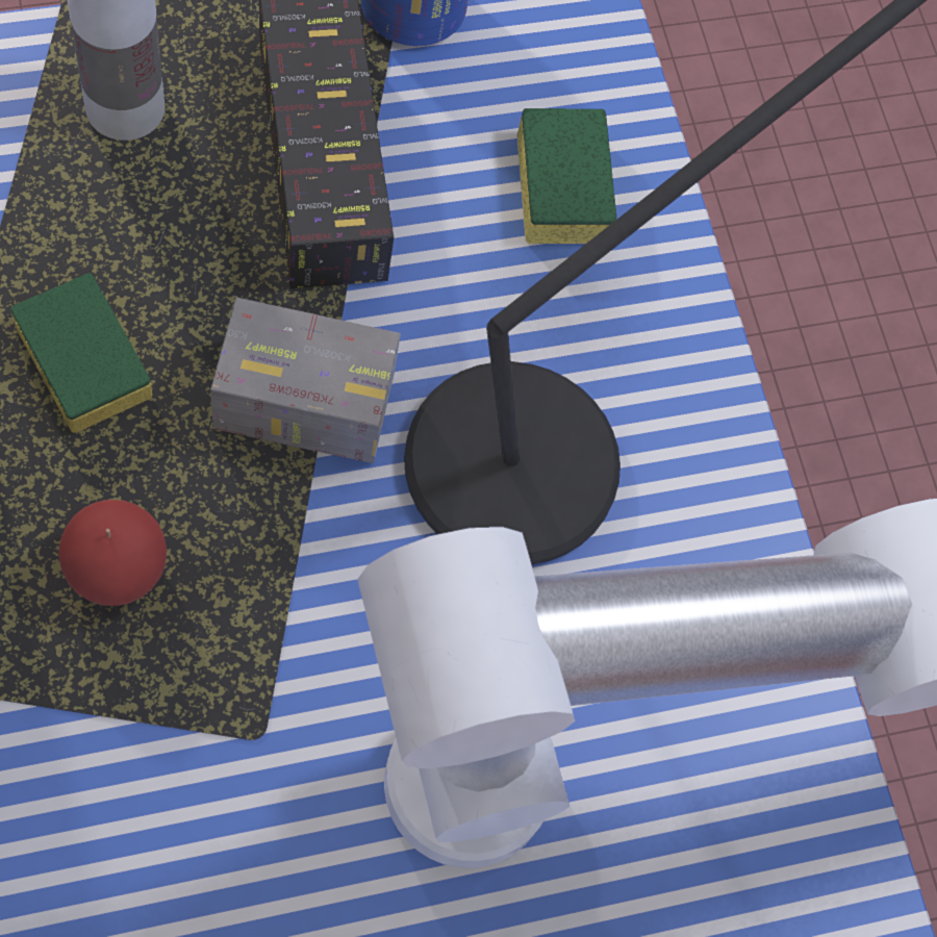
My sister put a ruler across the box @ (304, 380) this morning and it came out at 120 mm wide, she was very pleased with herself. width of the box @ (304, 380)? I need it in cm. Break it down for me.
True span ≈ 12.0 cm, as given
So the width is 12.0 cm.
